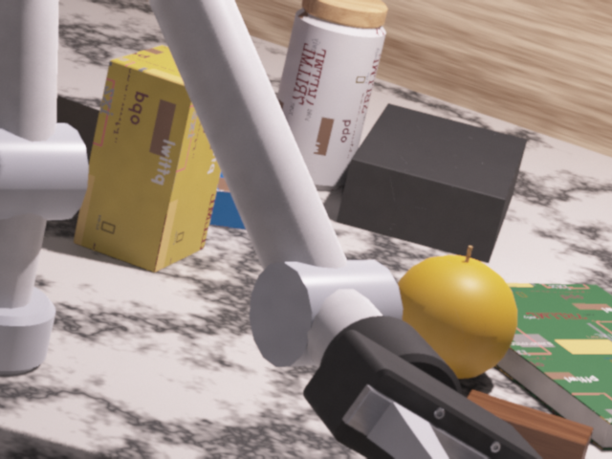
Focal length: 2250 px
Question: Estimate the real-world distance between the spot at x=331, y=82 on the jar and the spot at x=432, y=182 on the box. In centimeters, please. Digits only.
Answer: 11.7

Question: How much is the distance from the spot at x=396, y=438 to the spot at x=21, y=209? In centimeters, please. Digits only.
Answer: 33.1

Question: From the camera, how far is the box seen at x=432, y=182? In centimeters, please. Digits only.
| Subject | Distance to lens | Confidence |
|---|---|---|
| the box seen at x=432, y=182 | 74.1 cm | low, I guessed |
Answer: 161.2

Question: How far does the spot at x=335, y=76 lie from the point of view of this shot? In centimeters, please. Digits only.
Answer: 166.5

